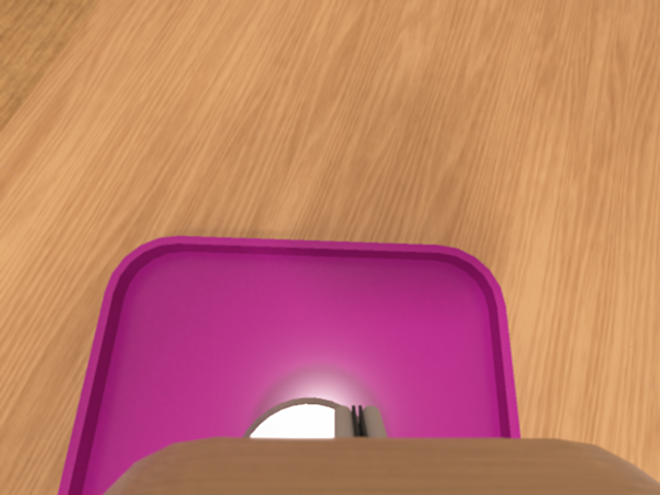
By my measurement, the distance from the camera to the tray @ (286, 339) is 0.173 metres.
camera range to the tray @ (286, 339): 0.173 metres
